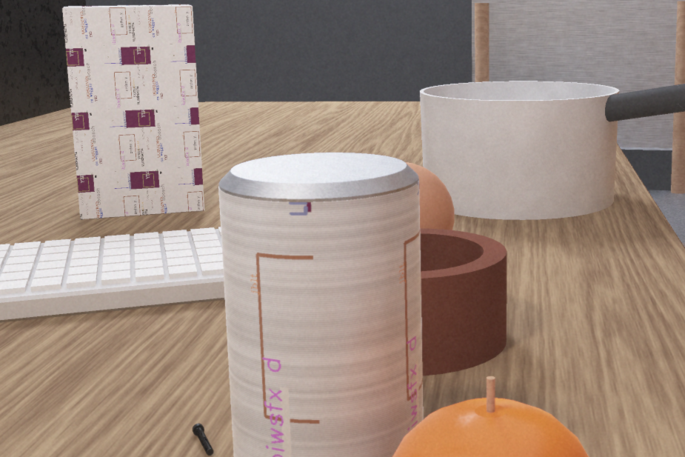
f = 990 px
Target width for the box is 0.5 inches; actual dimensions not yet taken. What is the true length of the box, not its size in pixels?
6.7 inches
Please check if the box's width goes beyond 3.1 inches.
yes
